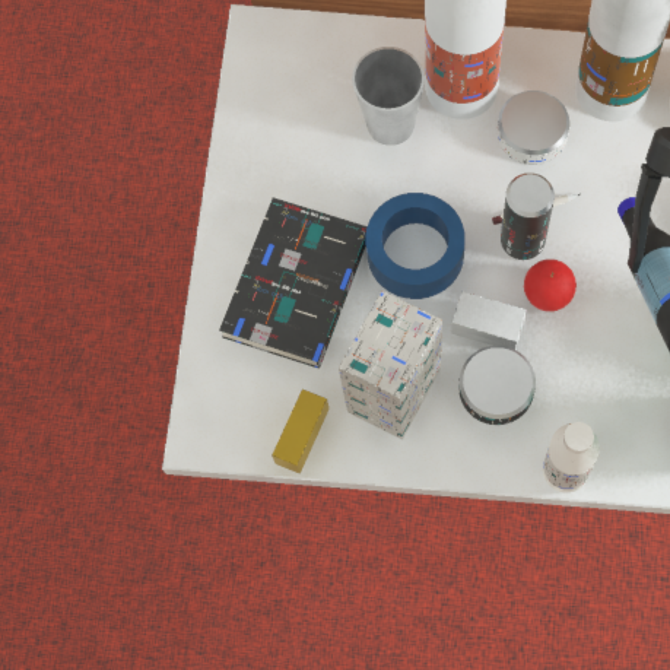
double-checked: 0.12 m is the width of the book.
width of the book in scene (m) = 0.12
